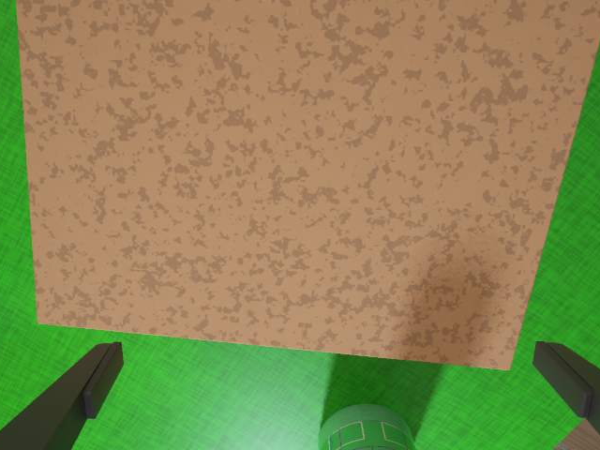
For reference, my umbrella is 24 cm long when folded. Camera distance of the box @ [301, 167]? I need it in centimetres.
20.3

